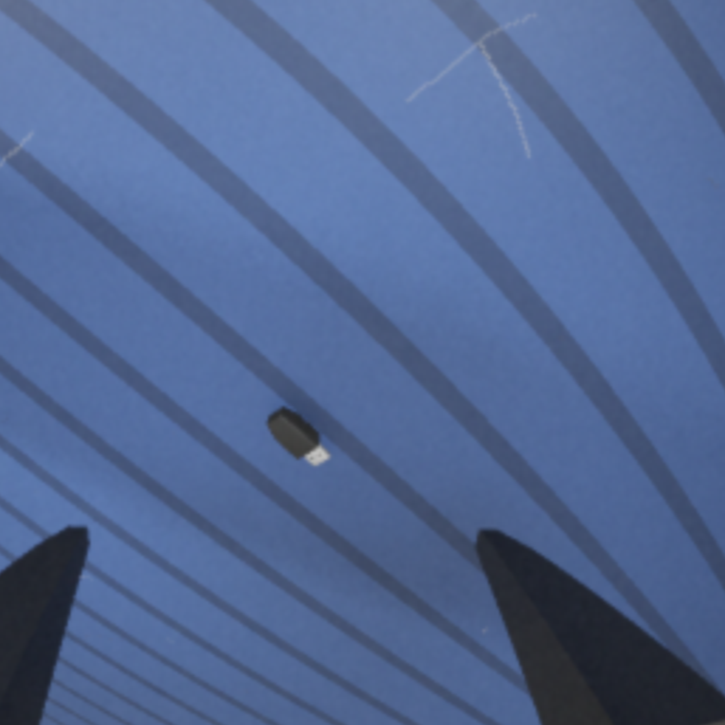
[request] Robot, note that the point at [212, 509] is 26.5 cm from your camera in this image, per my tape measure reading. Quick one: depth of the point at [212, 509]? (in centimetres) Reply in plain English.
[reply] You said it's 26.5 cm.
